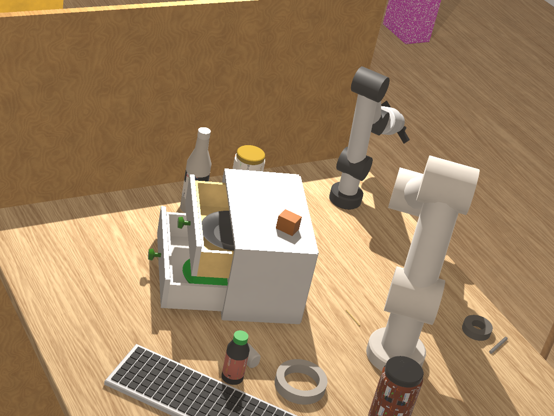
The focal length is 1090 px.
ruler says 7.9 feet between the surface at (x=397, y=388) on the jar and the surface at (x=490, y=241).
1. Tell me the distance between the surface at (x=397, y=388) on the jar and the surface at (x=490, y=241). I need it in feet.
7.9 feet
